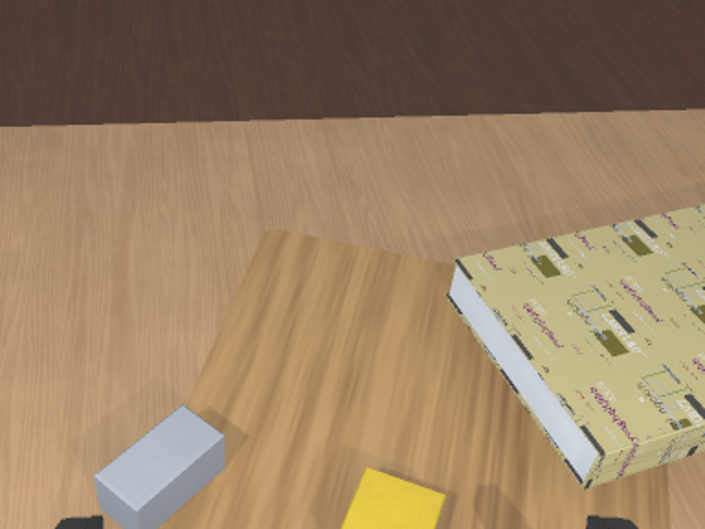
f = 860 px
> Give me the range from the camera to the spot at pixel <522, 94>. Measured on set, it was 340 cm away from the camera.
340 cm.
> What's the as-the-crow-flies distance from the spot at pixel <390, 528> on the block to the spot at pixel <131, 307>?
25.7 cm.
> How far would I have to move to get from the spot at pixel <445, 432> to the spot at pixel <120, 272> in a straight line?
26.7 cm.
